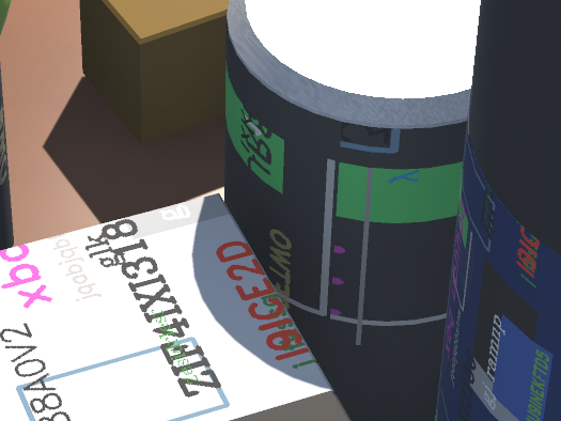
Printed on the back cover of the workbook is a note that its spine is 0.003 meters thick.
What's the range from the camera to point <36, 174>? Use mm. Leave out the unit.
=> 606
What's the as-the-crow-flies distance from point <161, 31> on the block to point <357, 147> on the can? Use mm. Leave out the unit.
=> 138
